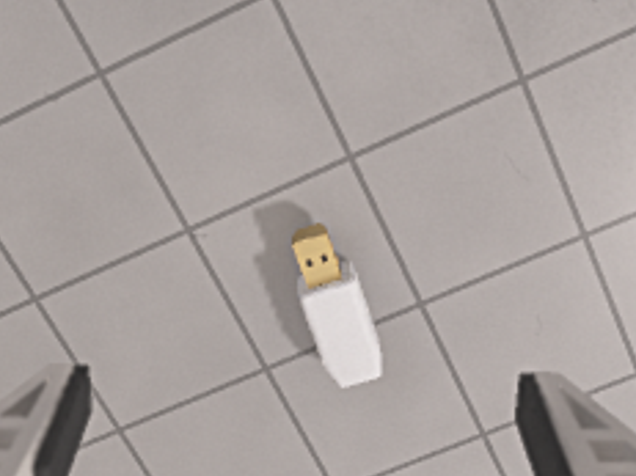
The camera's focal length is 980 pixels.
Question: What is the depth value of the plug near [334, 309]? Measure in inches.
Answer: 8.7

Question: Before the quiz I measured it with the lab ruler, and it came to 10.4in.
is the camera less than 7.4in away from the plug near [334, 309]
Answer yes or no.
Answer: No

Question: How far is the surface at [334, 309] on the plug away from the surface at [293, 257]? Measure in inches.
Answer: 0.8

